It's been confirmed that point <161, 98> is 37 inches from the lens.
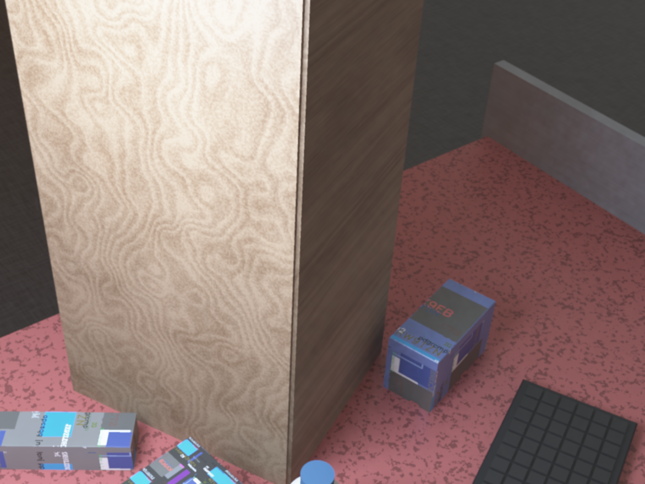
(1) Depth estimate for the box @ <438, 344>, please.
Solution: The camera is 51 inches from the box @ <438, 344>.
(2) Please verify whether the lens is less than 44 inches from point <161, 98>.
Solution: yes
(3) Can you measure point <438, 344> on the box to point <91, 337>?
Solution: I get 19 inches.
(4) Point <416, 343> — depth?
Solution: 51 inches.
